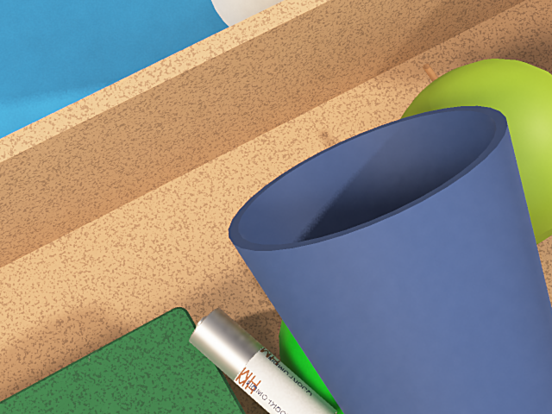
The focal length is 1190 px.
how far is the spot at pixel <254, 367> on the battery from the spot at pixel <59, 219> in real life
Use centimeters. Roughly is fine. 10 cm
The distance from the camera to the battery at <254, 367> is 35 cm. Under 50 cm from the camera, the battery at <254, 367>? Yes
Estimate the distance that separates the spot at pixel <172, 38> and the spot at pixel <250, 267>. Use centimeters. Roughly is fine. 18 cm
